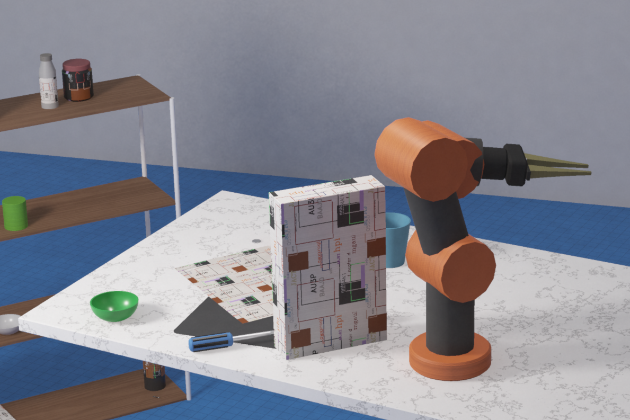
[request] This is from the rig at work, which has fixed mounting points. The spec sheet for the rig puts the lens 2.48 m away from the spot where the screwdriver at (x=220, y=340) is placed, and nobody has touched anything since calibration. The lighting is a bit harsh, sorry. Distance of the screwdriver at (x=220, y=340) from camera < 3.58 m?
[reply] yes
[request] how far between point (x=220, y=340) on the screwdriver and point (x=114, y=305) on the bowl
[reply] It comes to 0.21 m.
